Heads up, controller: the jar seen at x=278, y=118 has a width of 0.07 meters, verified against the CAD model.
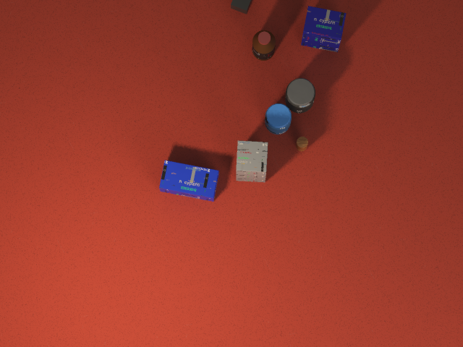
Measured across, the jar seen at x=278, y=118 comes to 0.07 meters.
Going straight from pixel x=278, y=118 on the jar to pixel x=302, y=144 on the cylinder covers 0.1 meters.
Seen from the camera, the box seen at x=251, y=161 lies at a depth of 5.05 meters.
